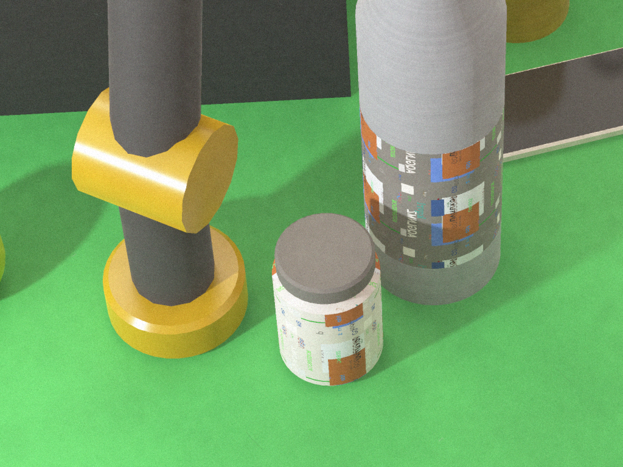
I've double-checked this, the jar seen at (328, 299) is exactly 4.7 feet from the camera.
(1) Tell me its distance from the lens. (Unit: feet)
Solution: 4.7
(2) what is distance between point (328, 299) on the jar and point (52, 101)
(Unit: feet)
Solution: 1
